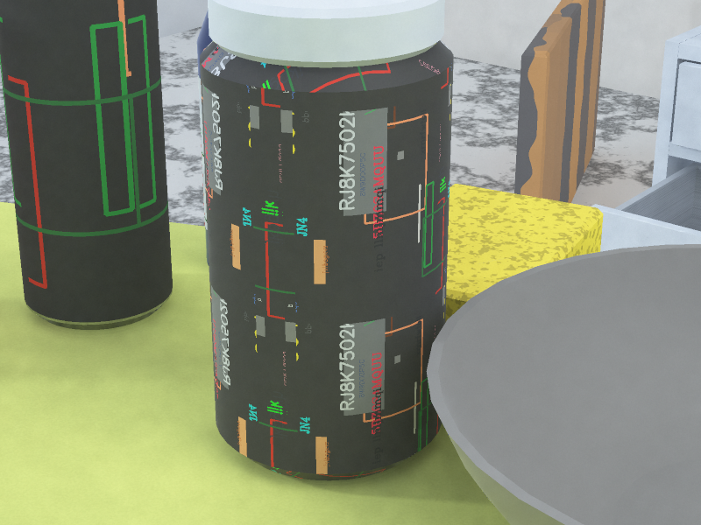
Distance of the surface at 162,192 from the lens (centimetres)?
48.8 cm
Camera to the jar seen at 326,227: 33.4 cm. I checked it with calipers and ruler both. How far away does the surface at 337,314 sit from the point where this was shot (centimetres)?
34.4 cm
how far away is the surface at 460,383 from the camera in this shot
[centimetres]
34.3 cm
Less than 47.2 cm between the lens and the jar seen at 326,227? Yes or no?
Yes
